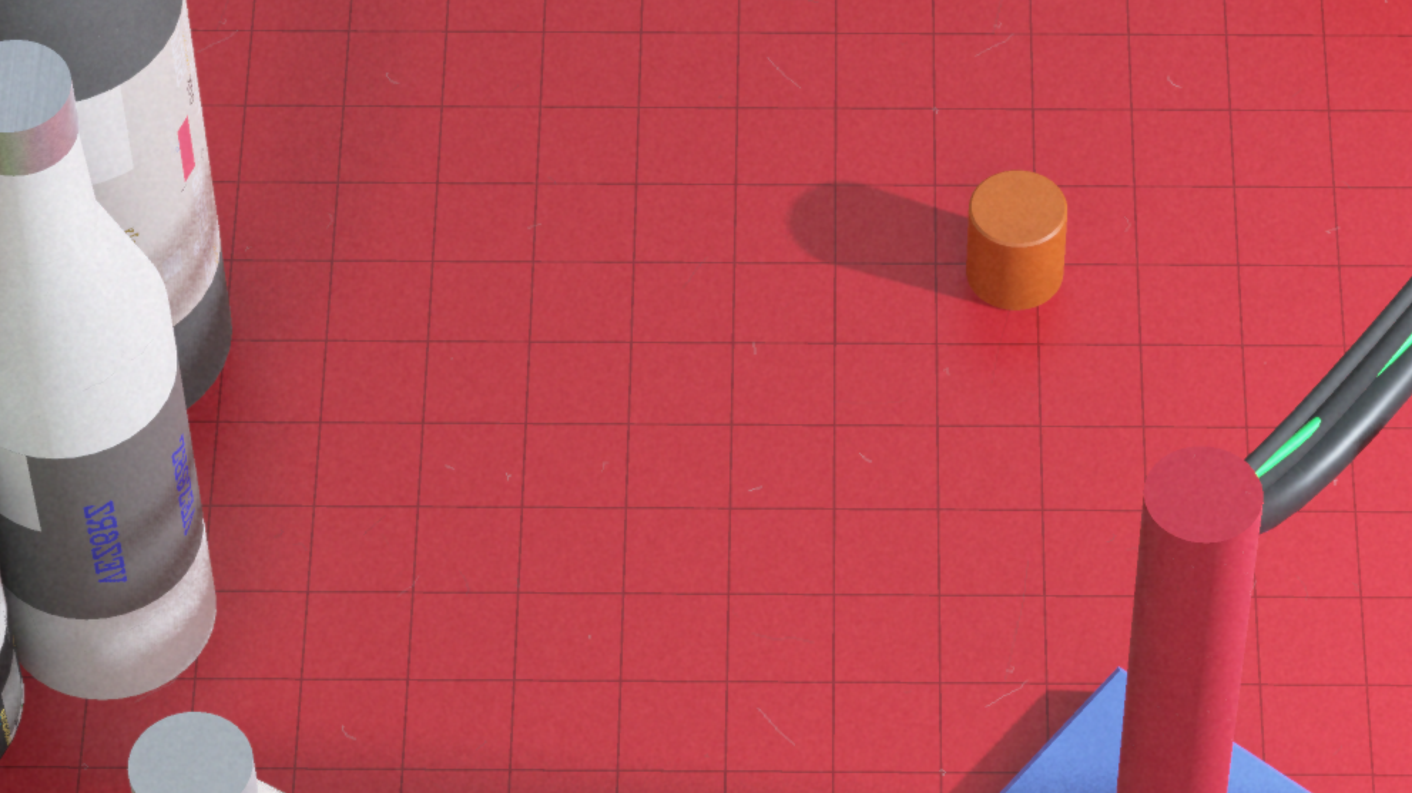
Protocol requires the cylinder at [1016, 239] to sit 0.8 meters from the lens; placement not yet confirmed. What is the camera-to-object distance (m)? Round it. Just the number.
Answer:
1.5
